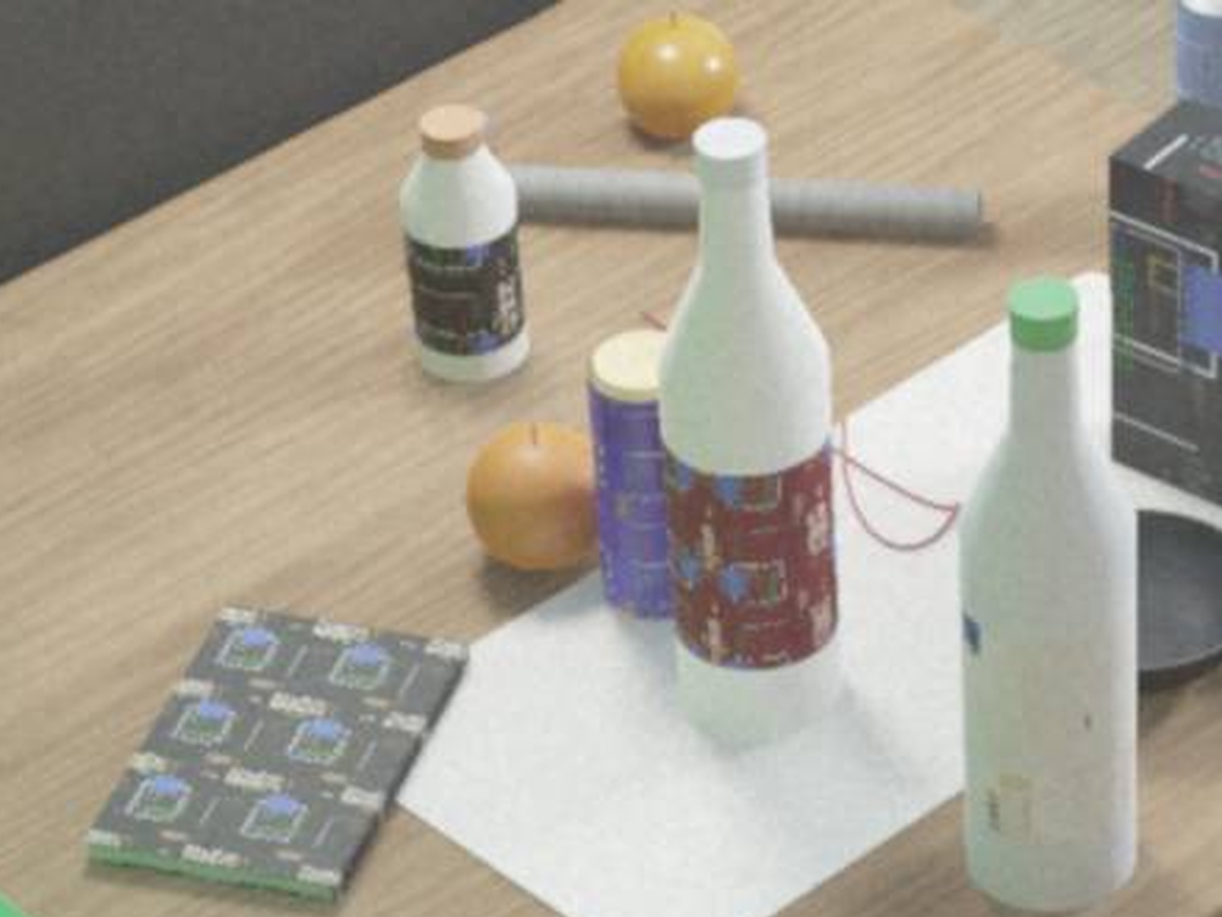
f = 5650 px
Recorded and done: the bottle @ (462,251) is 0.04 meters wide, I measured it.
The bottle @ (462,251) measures 0.04 meters across.
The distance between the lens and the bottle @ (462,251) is 1.98 meters.
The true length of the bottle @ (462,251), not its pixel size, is 0.1 meters.
